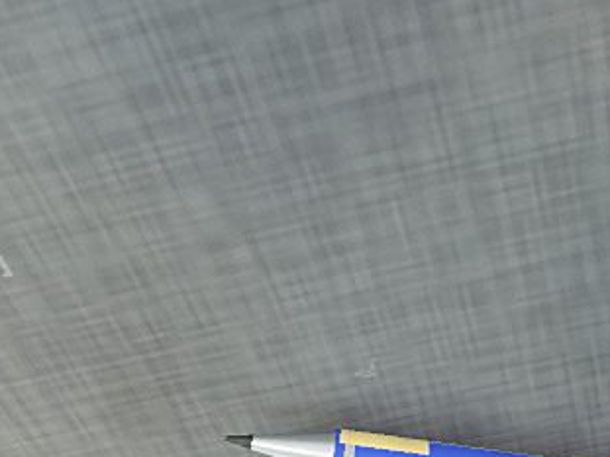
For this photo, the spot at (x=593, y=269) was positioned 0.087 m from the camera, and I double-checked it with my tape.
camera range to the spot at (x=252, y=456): 0.11 m
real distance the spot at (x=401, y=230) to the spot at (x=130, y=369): 0.043 m
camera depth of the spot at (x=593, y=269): 0.087 m
